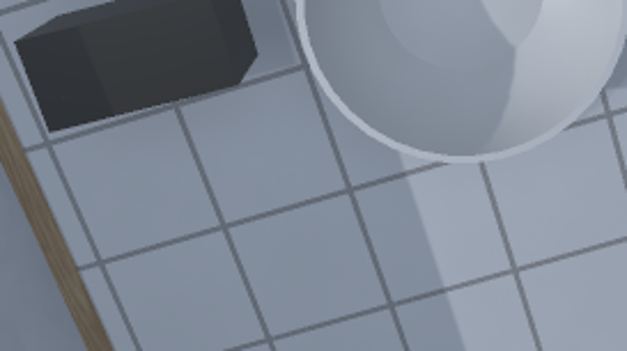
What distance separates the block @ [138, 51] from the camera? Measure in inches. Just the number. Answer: 15.9
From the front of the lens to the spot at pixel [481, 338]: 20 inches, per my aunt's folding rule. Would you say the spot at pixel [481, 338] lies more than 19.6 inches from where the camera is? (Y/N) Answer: Y.
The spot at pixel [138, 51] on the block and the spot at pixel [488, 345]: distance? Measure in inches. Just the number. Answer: 8.4
